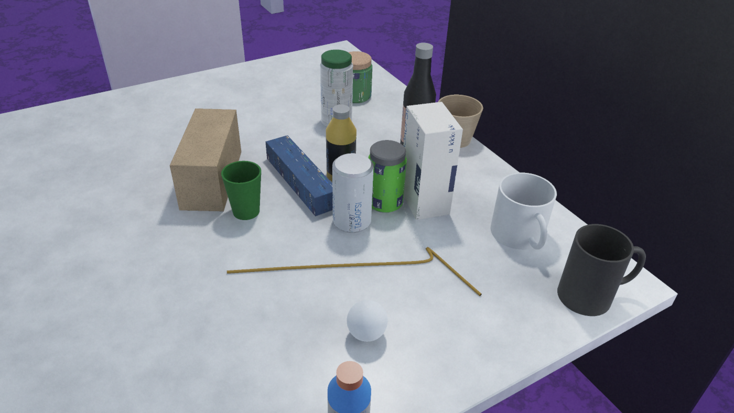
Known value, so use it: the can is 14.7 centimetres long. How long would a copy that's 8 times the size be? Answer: 117.6 centimetres
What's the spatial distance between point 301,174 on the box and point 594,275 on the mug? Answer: 57.2 centimetres
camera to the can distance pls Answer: 105.9 centimetres
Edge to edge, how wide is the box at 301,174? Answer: 6.4 centimetres
